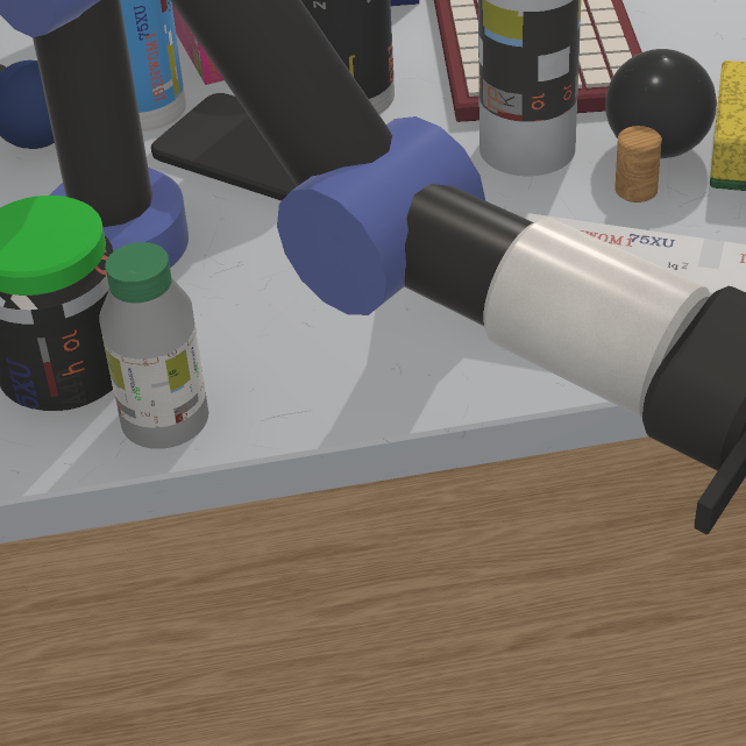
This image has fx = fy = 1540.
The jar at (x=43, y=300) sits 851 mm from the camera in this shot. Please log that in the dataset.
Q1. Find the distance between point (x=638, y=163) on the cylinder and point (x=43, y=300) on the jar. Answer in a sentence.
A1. The distance from point (x=638, y=163) on the cylinder to point (x=43, y=300) on the jar is 403 mm.

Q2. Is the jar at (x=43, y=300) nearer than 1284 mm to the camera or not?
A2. Yes

